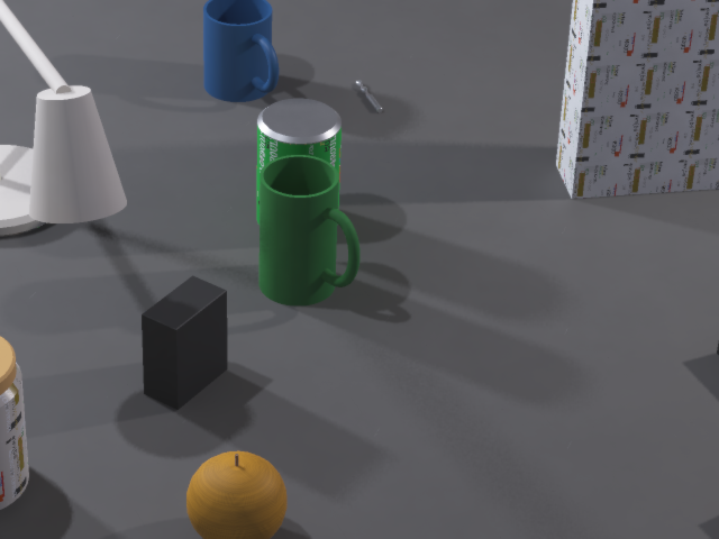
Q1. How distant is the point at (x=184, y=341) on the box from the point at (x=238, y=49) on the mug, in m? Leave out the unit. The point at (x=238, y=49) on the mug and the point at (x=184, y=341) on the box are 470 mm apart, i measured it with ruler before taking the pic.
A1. 0.47

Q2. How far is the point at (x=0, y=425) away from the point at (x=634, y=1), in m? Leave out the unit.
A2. 0.68

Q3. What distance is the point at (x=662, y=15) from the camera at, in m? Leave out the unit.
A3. 1.84

